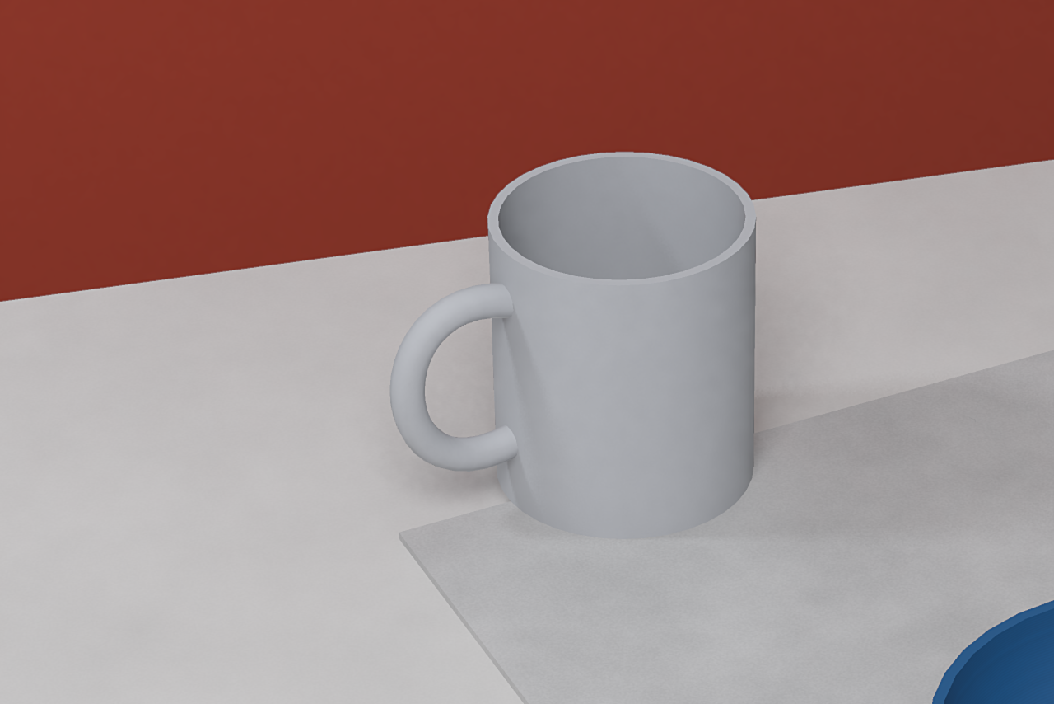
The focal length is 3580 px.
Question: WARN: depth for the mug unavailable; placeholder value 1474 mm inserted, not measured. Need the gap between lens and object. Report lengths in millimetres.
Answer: 1011 mm

